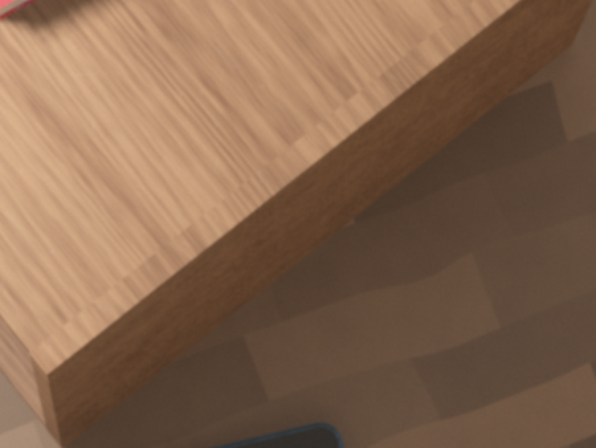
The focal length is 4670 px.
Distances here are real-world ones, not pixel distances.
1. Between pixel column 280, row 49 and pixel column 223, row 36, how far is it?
About 0.02 m, straight-line.
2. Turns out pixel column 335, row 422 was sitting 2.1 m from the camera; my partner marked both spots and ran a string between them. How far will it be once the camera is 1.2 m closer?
It works out to 0.9 m.
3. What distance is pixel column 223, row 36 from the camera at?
1.83 m from the camera.
